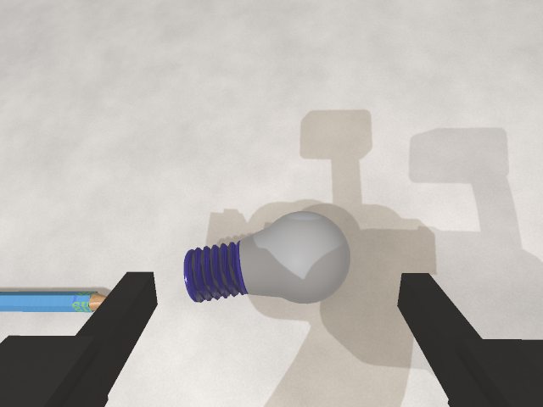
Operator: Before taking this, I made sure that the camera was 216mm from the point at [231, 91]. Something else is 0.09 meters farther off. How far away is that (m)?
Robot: 0.306
